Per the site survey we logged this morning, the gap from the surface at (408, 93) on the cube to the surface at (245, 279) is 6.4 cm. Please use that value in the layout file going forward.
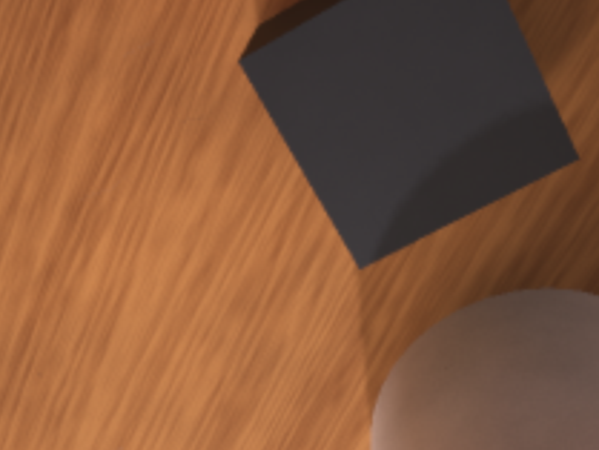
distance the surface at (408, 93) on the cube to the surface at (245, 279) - 6.4 cm.
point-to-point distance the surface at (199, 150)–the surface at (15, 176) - 3.6 cm.
